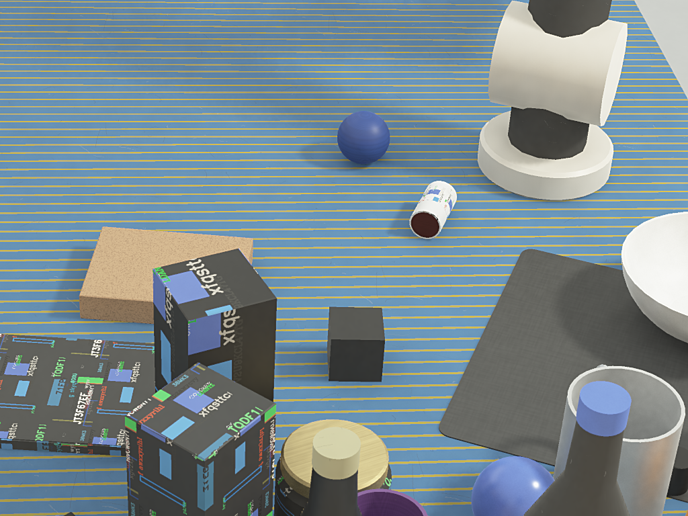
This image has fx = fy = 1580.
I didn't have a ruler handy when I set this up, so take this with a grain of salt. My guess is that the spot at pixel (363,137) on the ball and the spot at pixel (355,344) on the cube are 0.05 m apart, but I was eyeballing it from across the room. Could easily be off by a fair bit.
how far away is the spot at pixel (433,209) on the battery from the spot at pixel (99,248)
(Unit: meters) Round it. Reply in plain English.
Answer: Estimated: 0.33 m.
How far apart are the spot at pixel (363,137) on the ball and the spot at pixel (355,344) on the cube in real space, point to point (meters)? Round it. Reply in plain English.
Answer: My estimate is 0.35 m.
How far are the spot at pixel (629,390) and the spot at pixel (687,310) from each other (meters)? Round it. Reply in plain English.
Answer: About 0.26 m apart.
